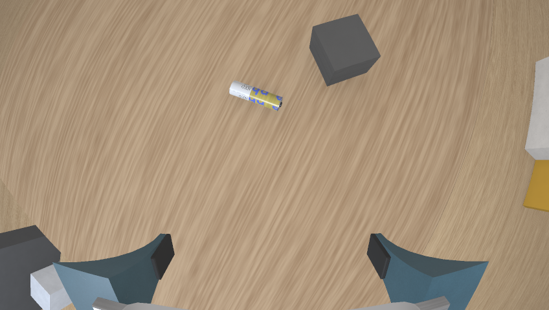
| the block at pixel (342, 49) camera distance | 19.4 cm. |
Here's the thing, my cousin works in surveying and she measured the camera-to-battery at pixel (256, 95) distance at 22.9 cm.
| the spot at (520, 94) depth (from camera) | 103.1 cm. |
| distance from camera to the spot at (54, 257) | 112.5 cm. |
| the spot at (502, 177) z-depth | 103.7 cm. |
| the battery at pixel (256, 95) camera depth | 22.9 cm. |
